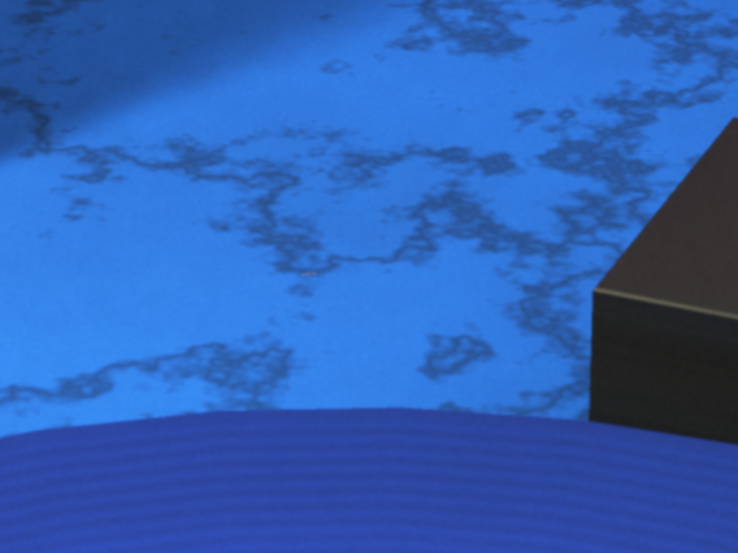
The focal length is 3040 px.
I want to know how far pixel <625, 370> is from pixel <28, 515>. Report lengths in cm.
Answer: approximately 7.6 cm
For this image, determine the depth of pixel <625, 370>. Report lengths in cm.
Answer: approximately 37.2 cm
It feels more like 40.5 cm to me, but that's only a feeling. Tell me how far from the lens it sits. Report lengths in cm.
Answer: approximately 37.2 cm
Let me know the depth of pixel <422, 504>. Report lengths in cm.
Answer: approximately 35 cm
